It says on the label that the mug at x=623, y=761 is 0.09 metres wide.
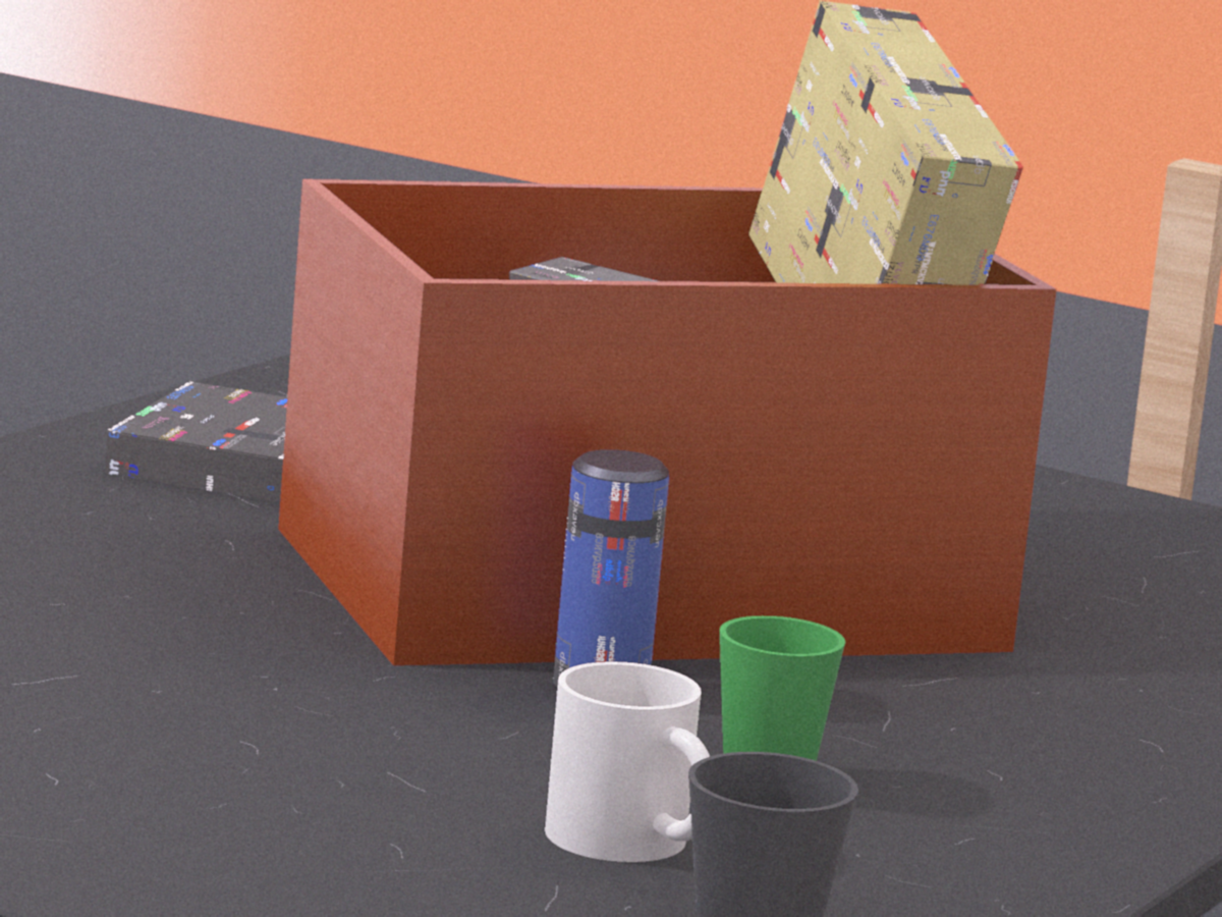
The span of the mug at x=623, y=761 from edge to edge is 0.09 metres.
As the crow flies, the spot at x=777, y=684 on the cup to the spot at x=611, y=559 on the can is 0.2 metres.
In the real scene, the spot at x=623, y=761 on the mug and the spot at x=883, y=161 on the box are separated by 0.63 metres, point to point.
